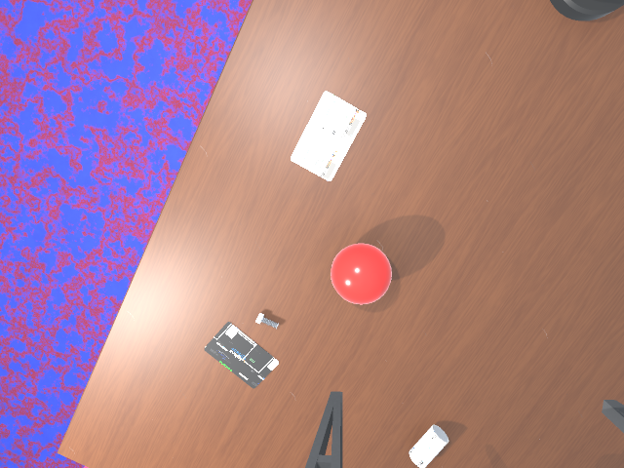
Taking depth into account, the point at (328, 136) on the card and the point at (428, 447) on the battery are 16 inches apart.
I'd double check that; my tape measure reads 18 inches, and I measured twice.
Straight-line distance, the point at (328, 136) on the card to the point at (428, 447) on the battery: 18 inches.
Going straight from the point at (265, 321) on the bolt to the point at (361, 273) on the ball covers 7 inches.
